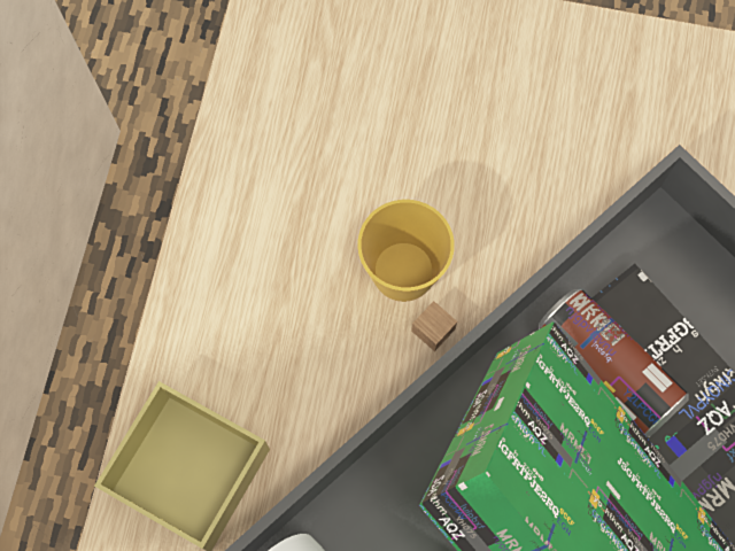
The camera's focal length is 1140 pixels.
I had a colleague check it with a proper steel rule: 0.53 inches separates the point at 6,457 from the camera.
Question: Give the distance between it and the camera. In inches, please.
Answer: That 0.53 inches doesn't fit this picture. I'd estimate 61.4 inches.

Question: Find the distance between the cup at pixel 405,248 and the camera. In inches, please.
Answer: 42.4 inches

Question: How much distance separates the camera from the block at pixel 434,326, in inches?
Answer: 40.5 inches

